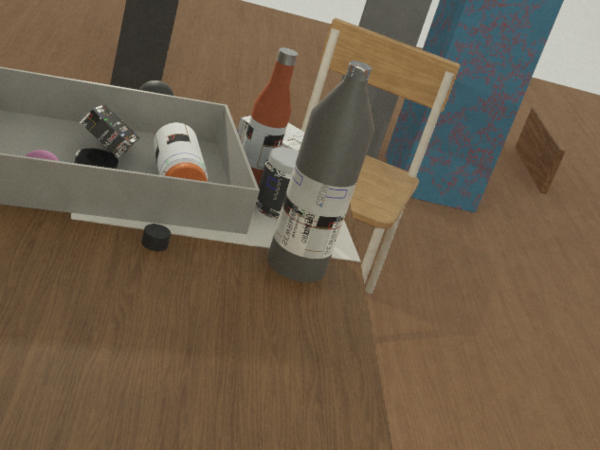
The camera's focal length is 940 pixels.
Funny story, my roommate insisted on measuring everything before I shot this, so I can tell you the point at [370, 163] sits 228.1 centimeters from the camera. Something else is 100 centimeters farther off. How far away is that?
328.1 centimeters
